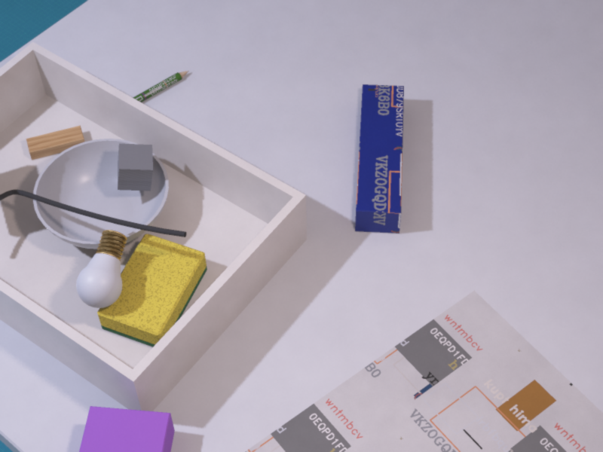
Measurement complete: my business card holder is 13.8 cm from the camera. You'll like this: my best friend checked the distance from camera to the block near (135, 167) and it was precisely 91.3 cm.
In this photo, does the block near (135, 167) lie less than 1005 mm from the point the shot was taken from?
yes
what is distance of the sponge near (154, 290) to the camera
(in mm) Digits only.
875
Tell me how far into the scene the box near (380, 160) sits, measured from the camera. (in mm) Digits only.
948
